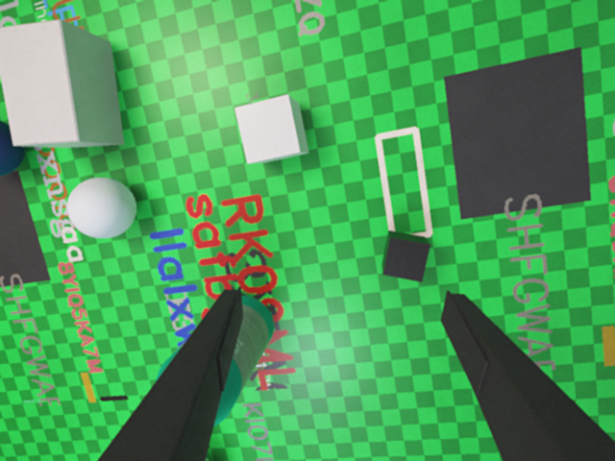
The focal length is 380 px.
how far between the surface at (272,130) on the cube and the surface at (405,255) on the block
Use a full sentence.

Measured point to point, the surface at (272,130) on the cube and the surface at (405,255) on the block are 104 mm apart.

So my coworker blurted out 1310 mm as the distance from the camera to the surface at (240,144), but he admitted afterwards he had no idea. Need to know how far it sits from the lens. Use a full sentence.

The camera sees the surface at (240,144) at a depth of 244 mm.

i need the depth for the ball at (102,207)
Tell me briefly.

The depth of the ball at (102,207) is 229 mm.

